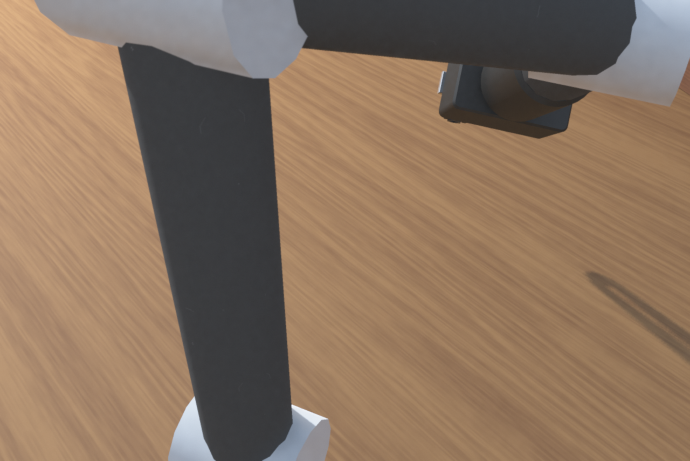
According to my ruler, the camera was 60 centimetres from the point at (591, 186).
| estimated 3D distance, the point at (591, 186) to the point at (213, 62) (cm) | 51 |
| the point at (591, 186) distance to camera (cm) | 60 |
